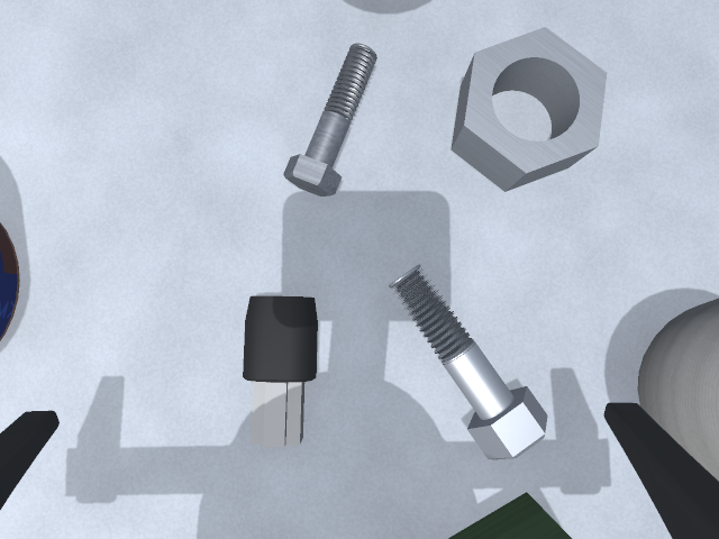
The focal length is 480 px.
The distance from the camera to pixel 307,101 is 13 centimeters.
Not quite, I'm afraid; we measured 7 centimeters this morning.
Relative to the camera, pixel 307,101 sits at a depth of 7 centimeters.
